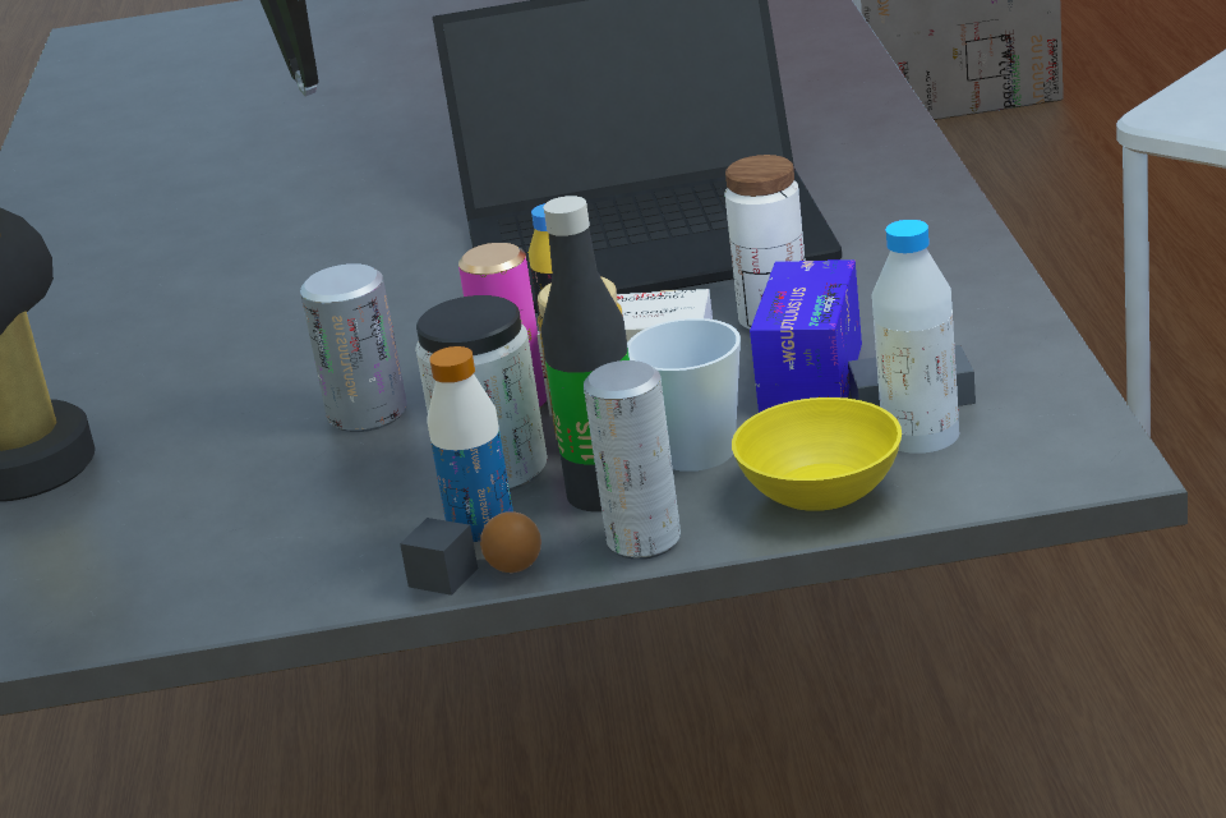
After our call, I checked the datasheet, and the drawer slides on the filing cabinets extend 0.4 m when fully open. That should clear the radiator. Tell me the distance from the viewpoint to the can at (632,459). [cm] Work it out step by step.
True span ≈ 5.1 cm
Endpoints: (596, 465), (669, 454)
Span in pixels = √((669 - 596)² + (465 - 454)²) = 74 px
Focal length ≈ 2200 px
Distance = focal length × true span / span in pixels = 2200 × 5.1 / 74 = 151.6 cm
